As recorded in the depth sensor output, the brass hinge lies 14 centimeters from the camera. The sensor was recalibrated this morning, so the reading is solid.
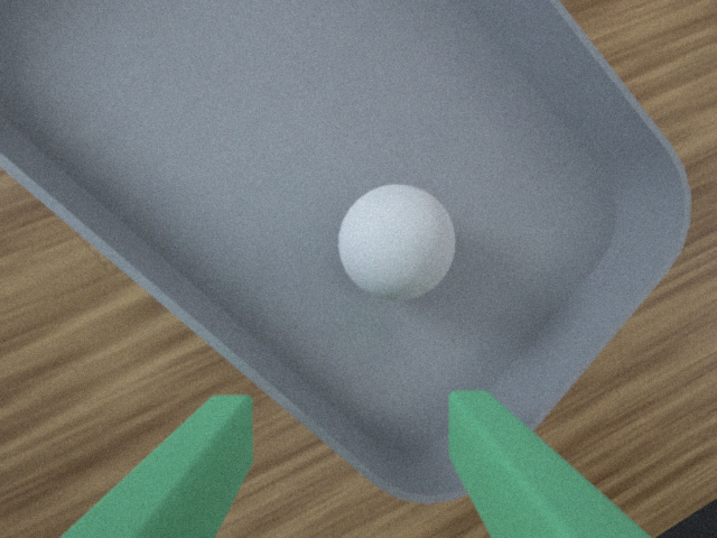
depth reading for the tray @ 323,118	15 centimeters
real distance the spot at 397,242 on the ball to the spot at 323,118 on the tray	7 centimeters
